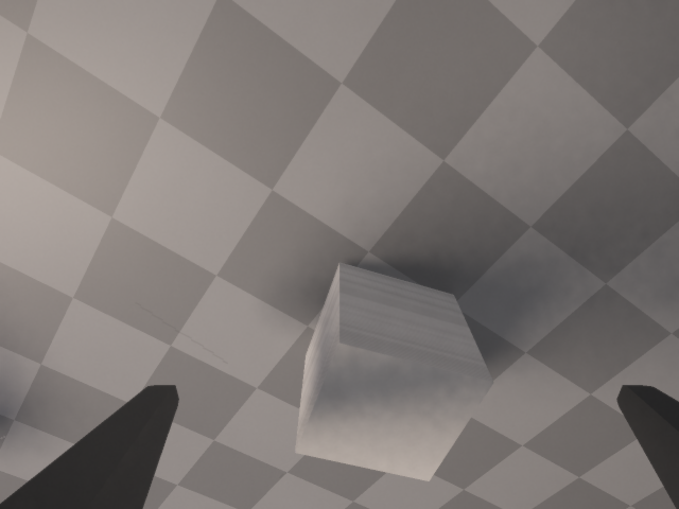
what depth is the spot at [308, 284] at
~0.098m

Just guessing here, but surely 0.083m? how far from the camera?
~0.098m

